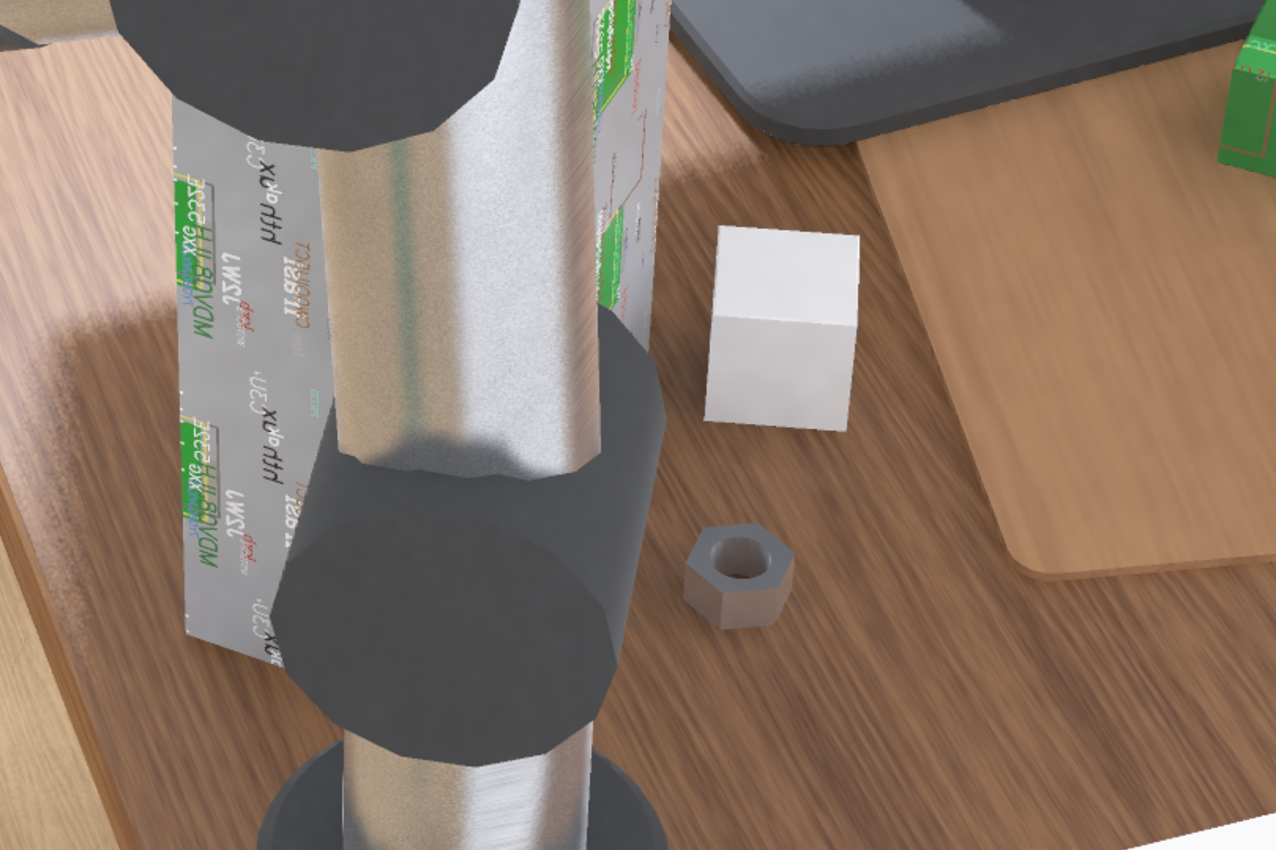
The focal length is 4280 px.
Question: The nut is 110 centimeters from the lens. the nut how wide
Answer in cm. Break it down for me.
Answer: Distance ≈ 110.0 cm, as given
Endpoints: (685, 577), (792, 577)
Size in pixels = 792 − 685 = 107 px
Physical size = distance × size in pixels / focal length = 110.0 × 107 / 4280 = 2.8 cm
